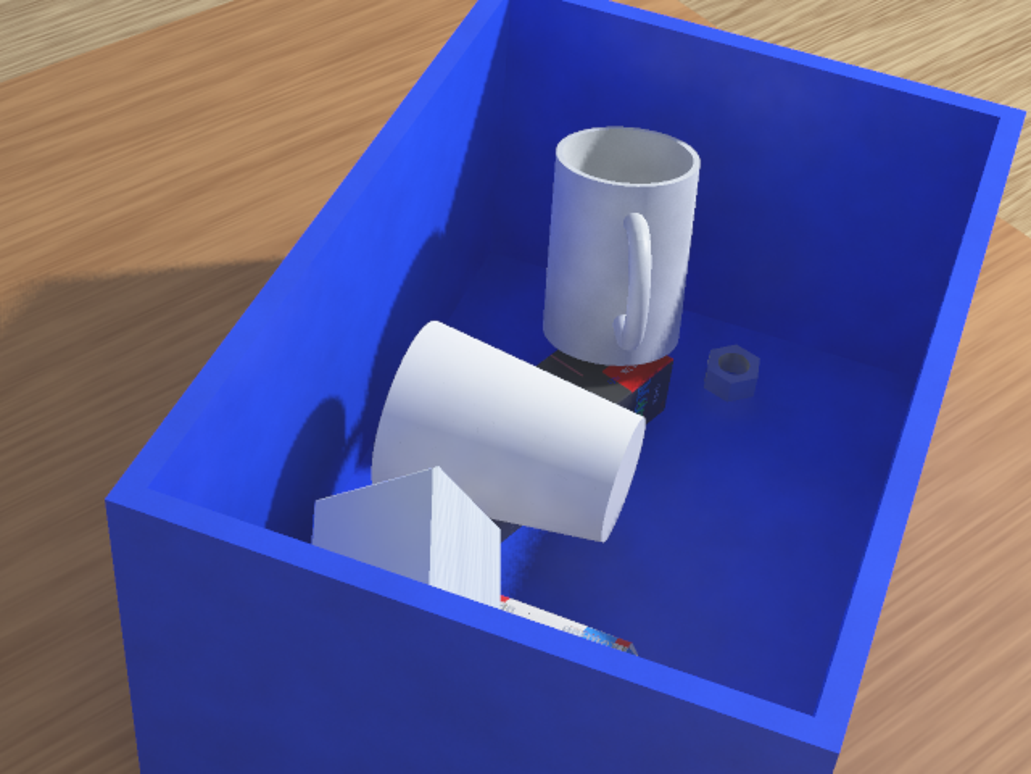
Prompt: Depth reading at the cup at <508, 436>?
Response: 74cm.

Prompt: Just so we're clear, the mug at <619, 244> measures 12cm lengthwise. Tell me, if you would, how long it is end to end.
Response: 12cm.

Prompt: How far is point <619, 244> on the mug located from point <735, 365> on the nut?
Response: 14cm.

